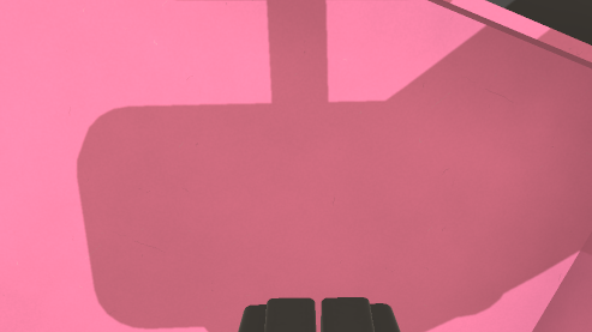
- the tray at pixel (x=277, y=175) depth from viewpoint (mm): 184
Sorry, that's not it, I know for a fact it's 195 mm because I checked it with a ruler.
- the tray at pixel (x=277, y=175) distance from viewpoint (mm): 195
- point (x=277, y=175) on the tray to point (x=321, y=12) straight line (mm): 53
